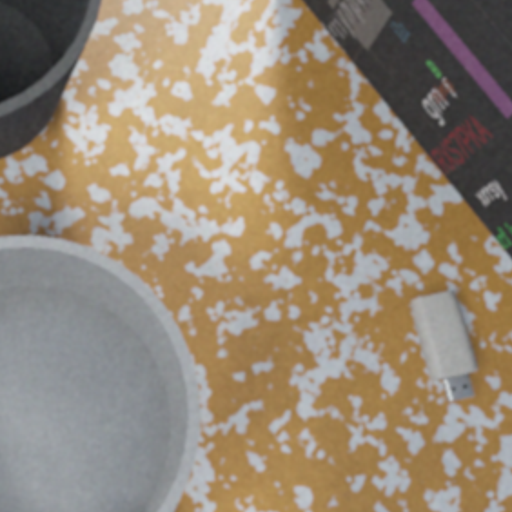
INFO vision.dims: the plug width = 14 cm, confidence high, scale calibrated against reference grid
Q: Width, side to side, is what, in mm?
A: I think there's been a mix-up: it looks like 14 millimetres, not 14 cm.
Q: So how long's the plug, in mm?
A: 31 millimetres
